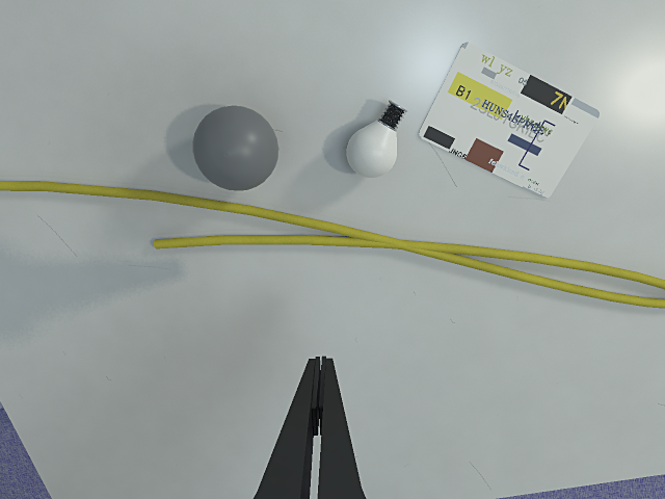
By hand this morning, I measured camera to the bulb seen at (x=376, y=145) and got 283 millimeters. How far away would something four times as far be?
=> 1132 millimeters
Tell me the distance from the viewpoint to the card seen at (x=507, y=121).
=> 304 millimeters
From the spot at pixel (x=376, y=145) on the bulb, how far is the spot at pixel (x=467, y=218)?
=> 93 millimeters
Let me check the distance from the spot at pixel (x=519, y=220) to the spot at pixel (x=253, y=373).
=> 238 millimeters
